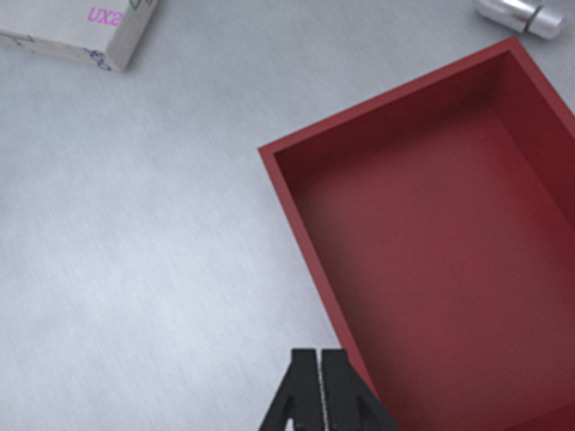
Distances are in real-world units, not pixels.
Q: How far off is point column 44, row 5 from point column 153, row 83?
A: 8.2 centimetres
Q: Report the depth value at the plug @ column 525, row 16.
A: 22.1 centimetres
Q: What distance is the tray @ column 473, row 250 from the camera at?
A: 20.2 centimetres
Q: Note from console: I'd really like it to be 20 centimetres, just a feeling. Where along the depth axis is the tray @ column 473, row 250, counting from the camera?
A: 20.2 centimetres
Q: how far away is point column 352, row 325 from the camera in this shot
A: 20 centimetres
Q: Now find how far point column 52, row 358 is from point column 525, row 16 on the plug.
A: 28.3 centimetres
